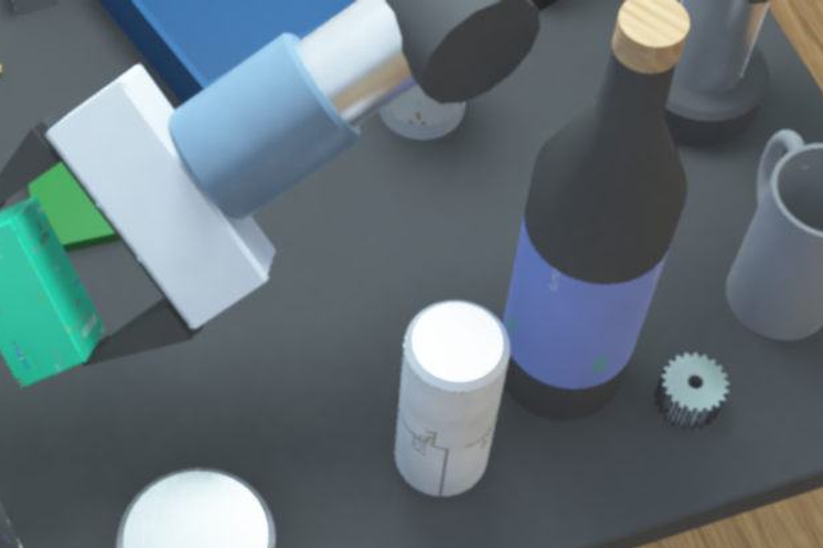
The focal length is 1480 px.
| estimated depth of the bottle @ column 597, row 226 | 70 cm |
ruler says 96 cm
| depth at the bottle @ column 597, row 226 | 96 cm |
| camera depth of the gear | 116 cm |
